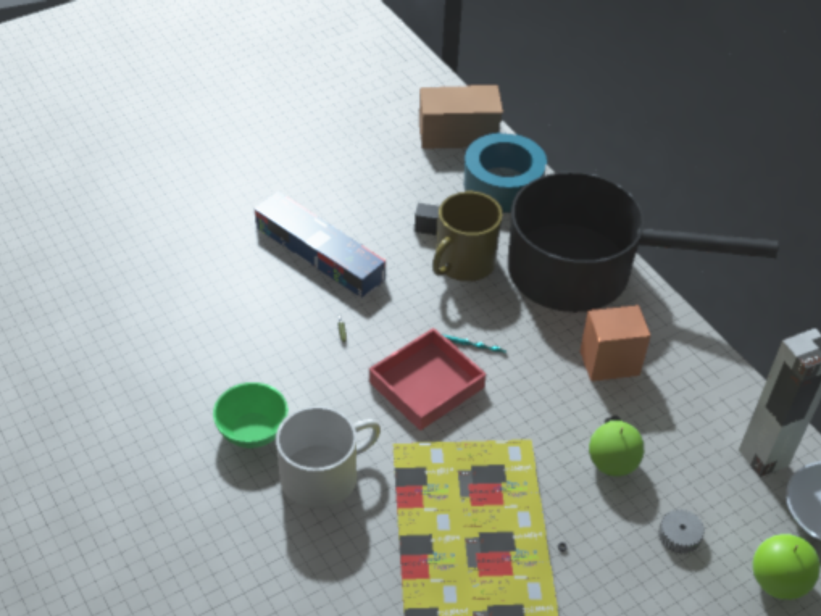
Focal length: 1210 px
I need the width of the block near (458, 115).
0.12m.

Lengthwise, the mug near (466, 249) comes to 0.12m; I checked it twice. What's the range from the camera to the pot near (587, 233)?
1.74m.

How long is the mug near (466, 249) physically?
0.12m.

